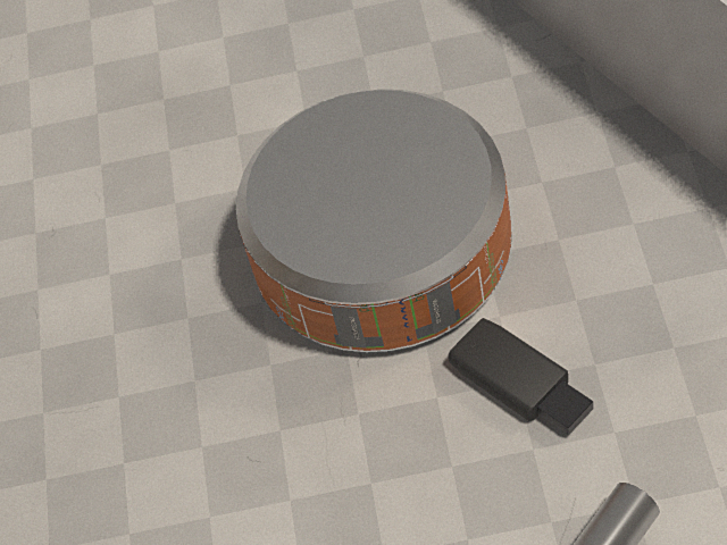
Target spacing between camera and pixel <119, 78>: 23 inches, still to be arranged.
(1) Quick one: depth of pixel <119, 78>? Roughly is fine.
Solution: ~24 inches
